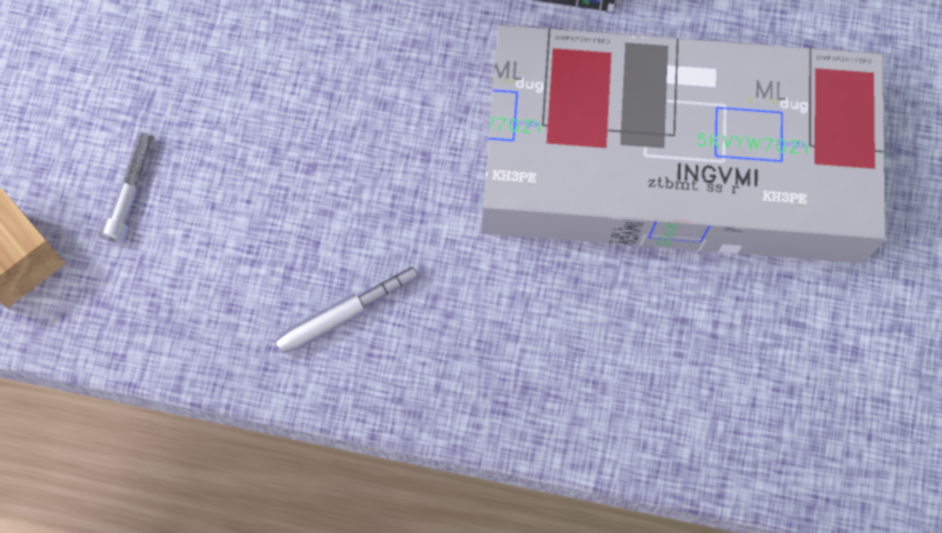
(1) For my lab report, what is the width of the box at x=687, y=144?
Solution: 10 cm
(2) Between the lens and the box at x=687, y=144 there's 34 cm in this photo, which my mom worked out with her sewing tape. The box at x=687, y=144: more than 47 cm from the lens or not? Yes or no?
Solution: no
